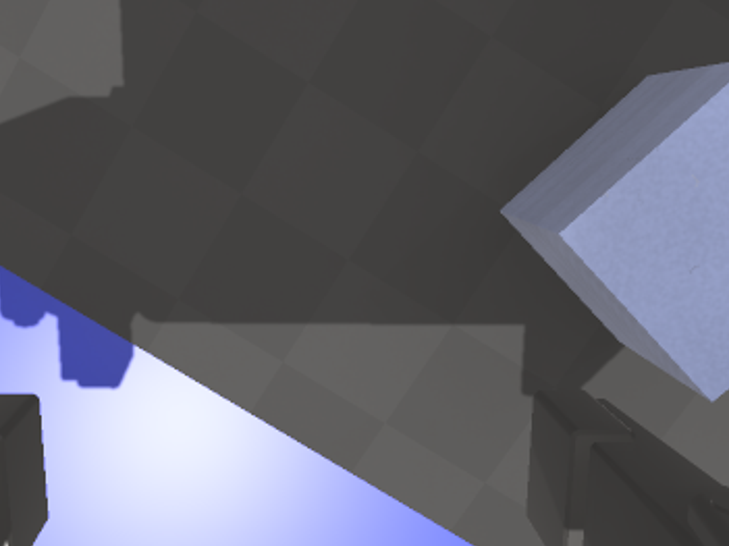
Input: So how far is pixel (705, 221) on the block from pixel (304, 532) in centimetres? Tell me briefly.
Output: Pixel (705, 221) on the block and pixel (304, 532) are 9 centimeters apart.
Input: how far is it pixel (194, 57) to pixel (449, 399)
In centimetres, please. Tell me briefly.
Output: As the crow flies, pixel (194, 57) to pixel (449, 399) is 7 centimeters.
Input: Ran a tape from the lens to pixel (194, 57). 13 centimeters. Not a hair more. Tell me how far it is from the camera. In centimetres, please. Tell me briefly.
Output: The camera is separated from pixel (194, 57) by 13 centimeters.
